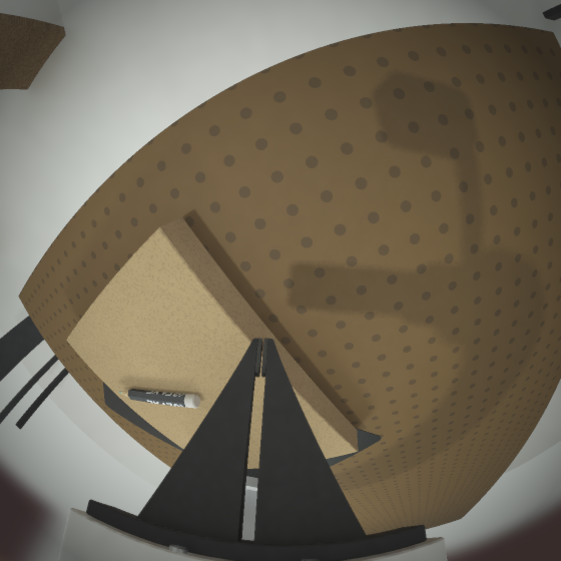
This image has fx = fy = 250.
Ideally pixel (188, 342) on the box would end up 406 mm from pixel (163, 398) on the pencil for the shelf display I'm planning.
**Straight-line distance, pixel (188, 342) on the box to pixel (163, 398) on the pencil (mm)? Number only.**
70

